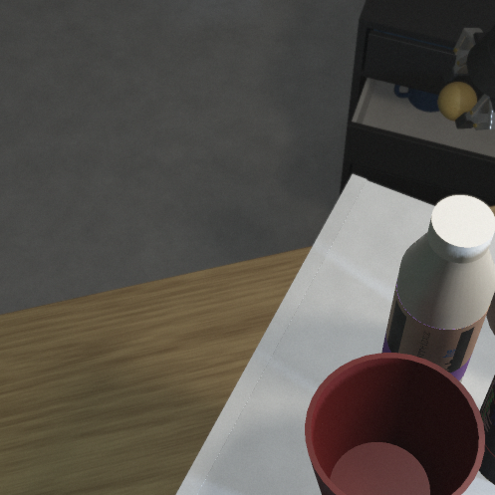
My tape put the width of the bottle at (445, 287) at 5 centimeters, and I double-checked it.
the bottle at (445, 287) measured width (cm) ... 5
